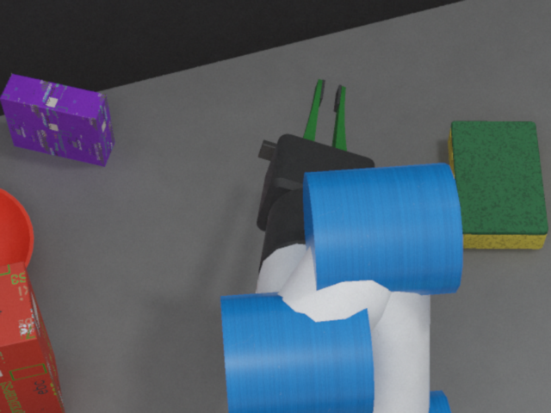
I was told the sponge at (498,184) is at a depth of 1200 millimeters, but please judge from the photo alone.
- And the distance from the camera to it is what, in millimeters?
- 1100 millimeters
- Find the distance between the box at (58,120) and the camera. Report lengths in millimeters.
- 1100 millimeters
